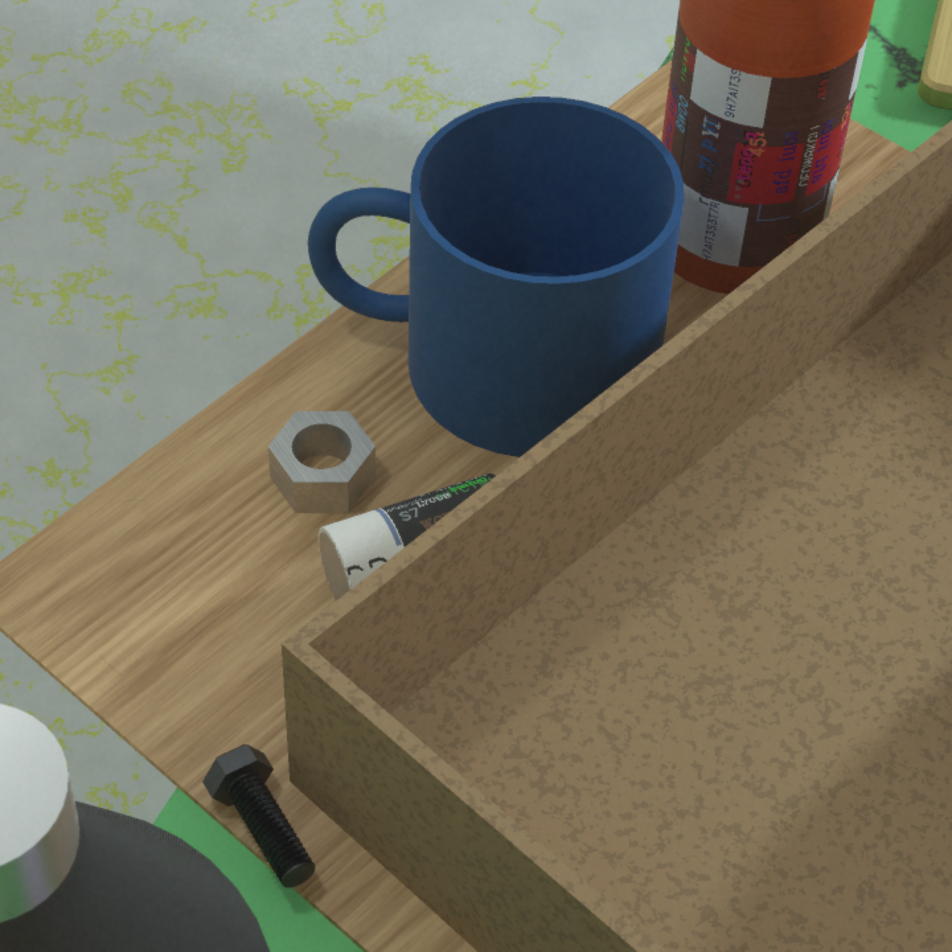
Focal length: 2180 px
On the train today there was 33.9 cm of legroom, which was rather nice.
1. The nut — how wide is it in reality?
~3.6 cm
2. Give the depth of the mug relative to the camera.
~80 cm
